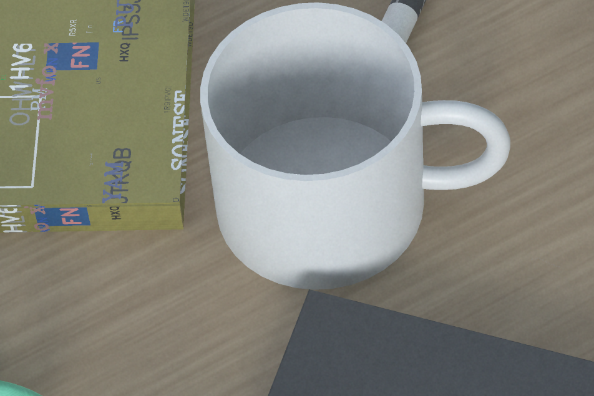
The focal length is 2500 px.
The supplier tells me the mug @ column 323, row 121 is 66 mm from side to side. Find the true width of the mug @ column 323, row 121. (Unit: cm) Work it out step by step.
Actual size: about 6.6 cm, as given
No estimate is needed, so the answer is 6.6 cm.
